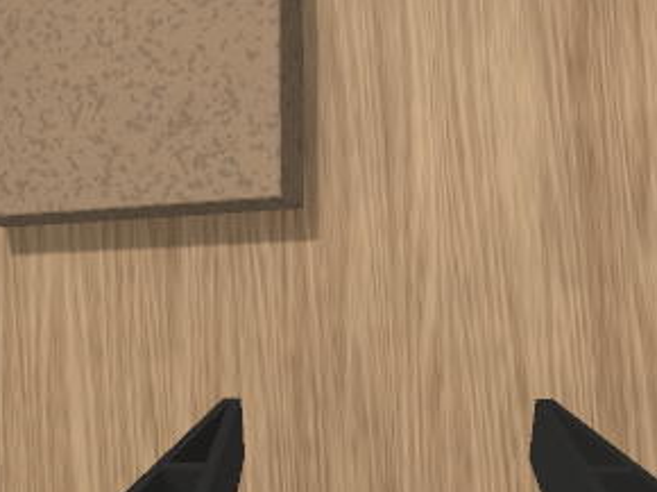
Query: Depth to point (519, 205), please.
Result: ~27.3 centimetres
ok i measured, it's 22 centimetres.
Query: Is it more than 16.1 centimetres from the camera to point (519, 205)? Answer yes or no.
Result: Yes
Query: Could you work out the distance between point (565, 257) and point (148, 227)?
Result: ~14.4 centimetres
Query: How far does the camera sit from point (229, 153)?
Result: ~22.7 centimetres
